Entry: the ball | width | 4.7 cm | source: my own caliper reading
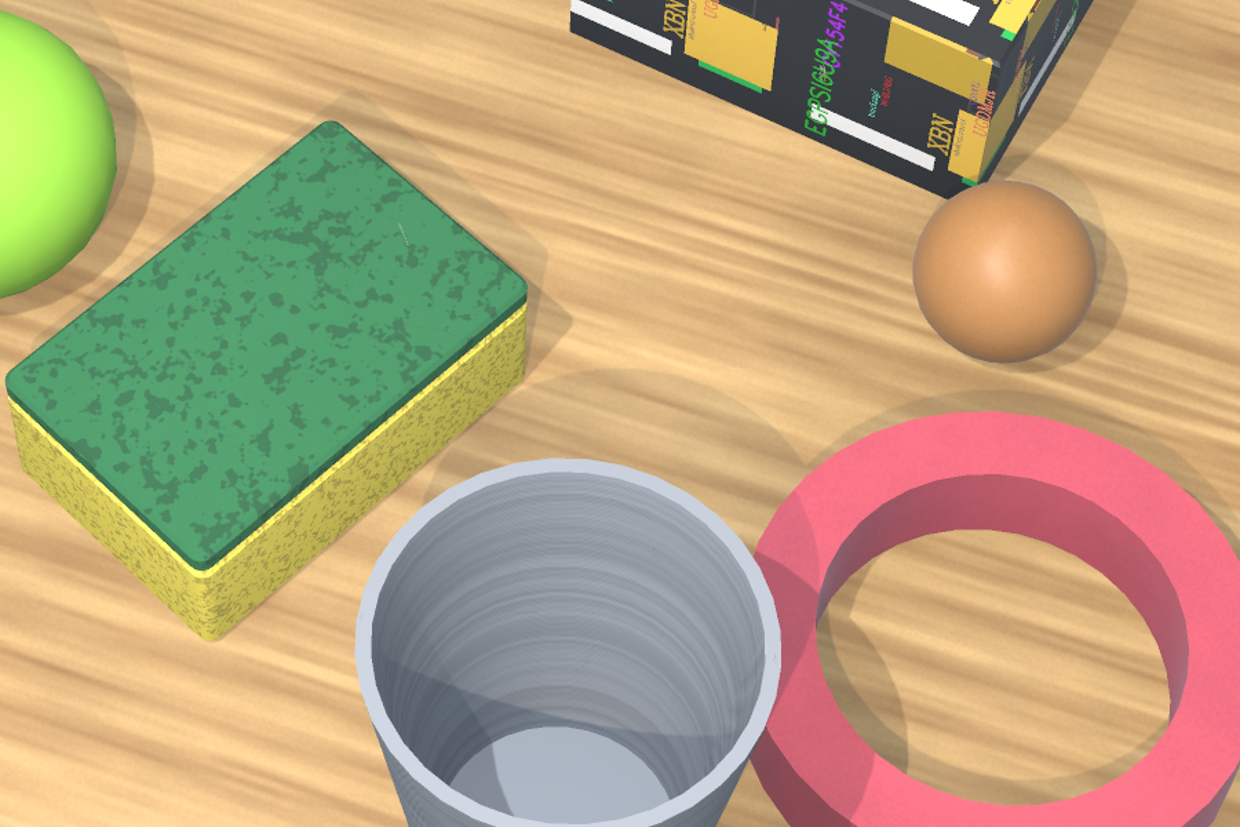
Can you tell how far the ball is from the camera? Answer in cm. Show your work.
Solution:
Physical span = 4.7 cm, as given
Edges: (940, 335), (1069, 207)
Span in the image = √((1069 − 940)² + (335 − 207)²) = 182 px
Focal length ≈ 3760 px
Distance from the camera = focal length × physical span ÷ span in the image = 3760 × 4.7 ÷ 182 = 97.1 cm
